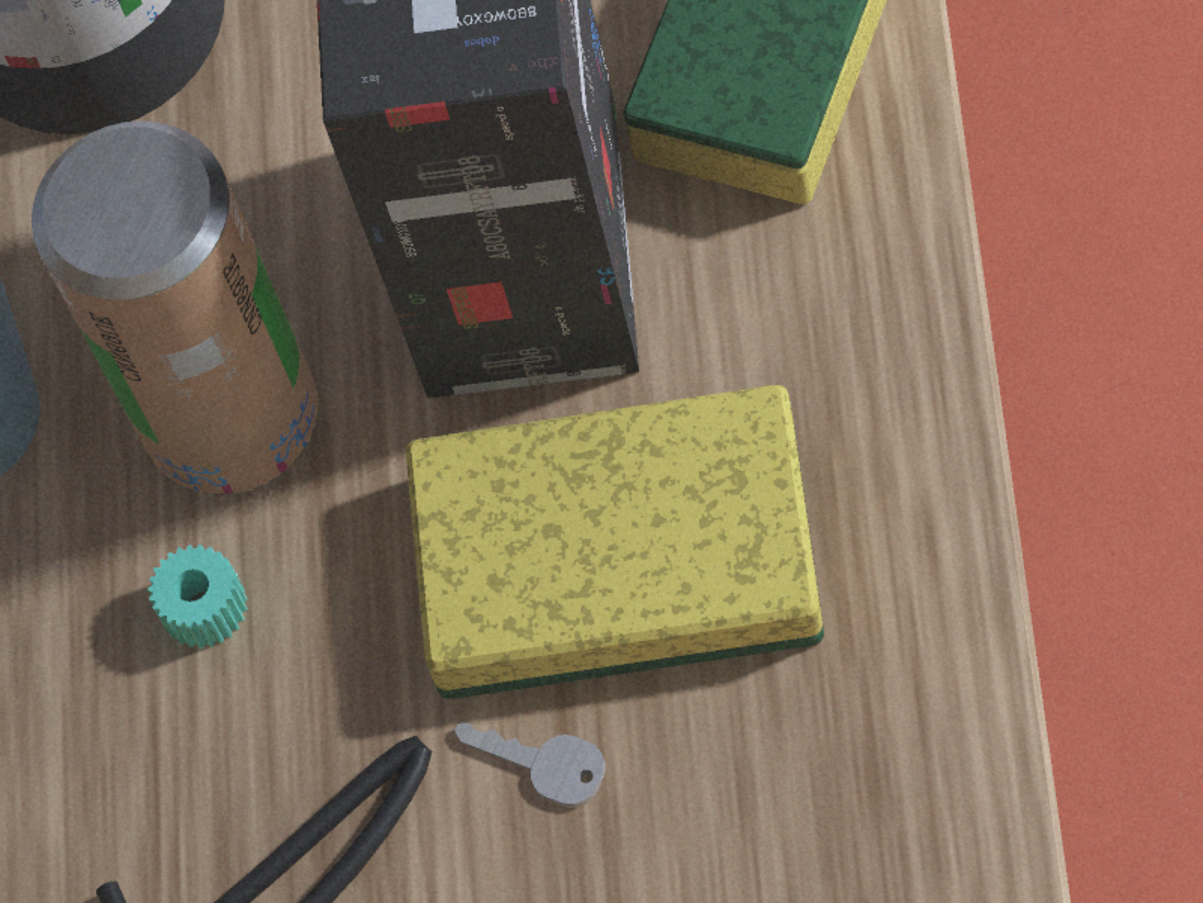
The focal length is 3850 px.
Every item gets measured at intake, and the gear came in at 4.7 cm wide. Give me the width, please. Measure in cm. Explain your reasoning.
Actual span ≈ 4.7 cm (given)
Answer: 4.7 cm
